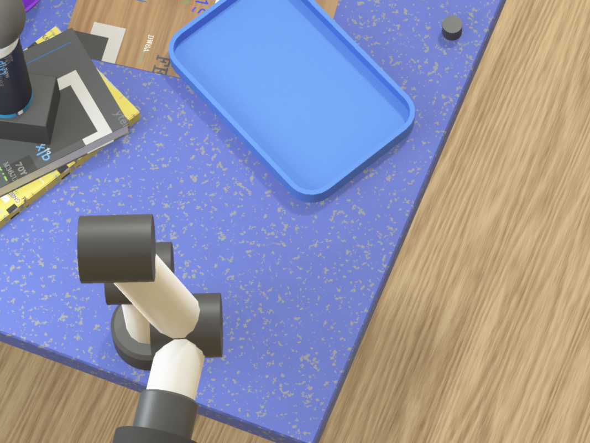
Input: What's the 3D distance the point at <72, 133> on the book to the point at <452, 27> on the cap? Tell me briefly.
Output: Straight line: 1.4 feet.
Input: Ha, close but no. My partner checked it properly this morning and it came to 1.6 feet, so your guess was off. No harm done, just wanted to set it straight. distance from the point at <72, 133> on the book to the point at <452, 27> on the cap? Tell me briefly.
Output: Using the given value, 1.6 feet.
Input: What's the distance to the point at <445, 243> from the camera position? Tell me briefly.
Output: 14.5 feet from the camera.
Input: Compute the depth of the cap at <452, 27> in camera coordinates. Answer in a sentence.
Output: That's 11.5 feet.
